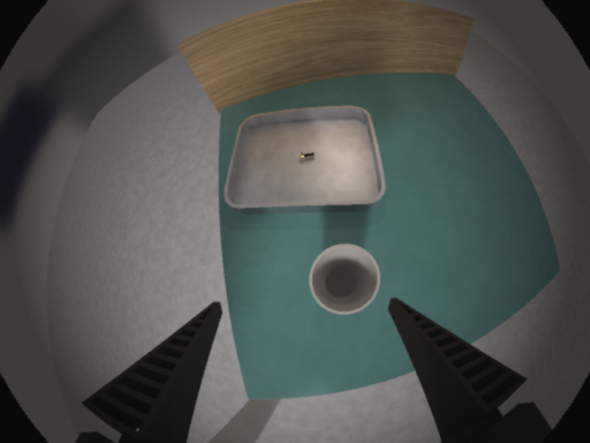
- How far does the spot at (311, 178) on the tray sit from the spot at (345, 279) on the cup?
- 19.1 centimeters
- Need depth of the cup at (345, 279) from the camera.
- 30.7 centimeters
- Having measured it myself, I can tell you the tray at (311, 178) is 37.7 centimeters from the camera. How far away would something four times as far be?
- 150.8 centimeters
